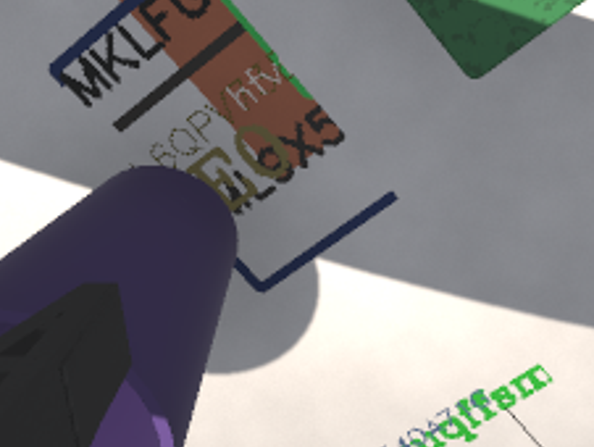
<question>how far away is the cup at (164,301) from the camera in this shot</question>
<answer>Approx. 24.1 cm</answer>
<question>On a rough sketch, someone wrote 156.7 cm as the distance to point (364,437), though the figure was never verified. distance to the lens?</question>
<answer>Approx. 34.2 cm</answer>
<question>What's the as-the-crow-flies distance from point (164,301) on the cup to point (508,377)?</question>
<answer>Approx. 13.7 cm</answer>
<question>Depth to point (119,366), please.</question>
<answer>Approx. 14.1 cm</answer>
